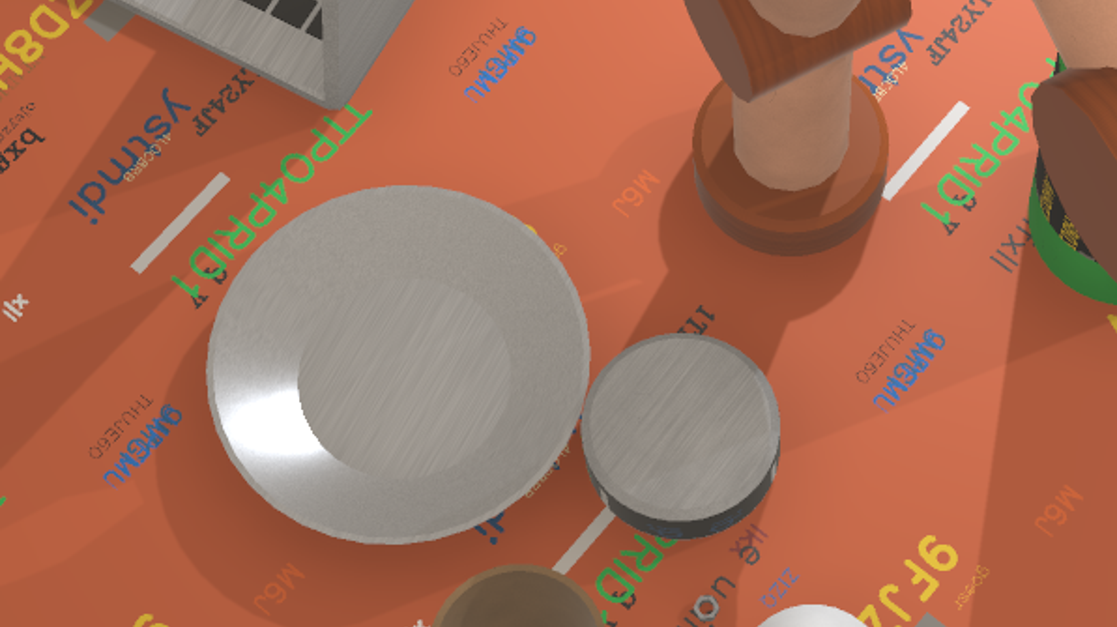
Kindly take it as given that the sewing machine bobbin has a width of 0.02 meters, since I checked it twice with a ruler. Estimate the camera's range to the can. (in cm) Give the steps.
Real size ≈ 8.3 cm
Edge pixels: (582, 436), (779, 436)
Size in the image = 779 - 582 = 197 px
Focal length ≈ 2920 px
Distance = focal length · real size / size in the image = 2920 · 8.3 / 197 = 123.0 cm
